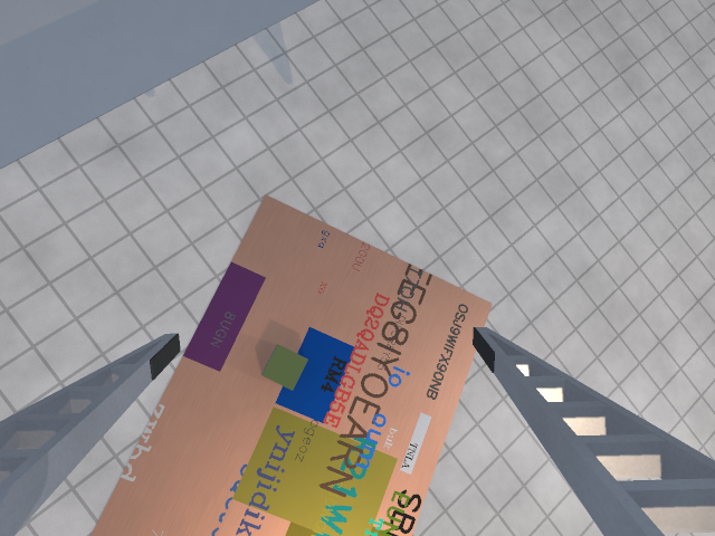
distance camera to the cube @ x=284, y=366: 36.5 cm
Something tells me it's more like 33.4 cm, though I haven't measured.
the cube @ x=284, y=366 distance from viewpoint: 36.5 cm
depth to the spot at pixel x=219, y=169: 41 cm
